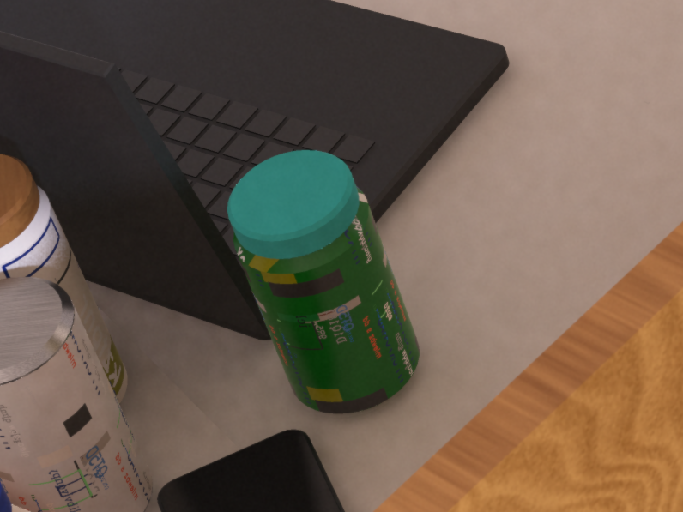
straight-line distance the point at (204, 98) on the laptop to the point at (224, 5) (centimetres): 8
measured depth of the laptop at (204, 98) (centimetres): 162
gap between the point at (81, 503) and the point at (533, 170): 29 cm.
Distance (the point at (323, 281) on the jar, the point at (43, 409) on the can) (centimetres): 13
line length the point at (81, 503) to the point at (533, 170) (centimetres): 29
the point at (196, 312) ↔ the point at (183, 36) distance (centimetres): 21
